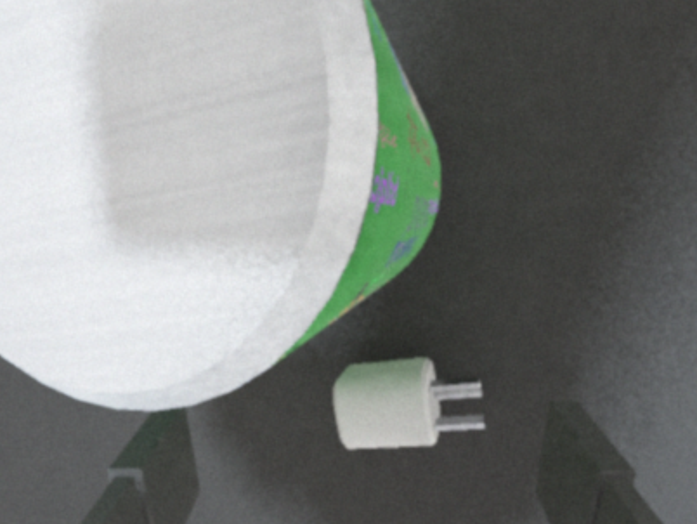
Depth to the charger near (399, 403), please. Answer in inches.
5.3 inches
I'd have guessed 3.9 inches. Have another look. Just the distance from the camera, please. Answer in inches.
5.3 inches
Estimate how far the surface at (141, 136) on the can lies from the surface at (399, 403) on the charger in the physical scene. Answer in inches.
4.2 inches
